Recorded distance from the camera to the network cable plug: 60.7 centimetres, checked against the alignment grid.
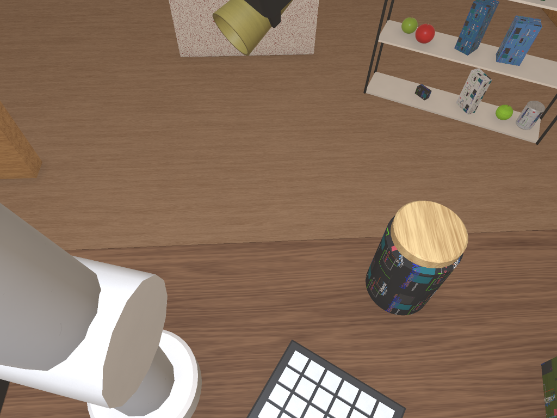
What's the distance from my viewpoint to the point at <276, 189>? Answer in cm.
About 161 cm.
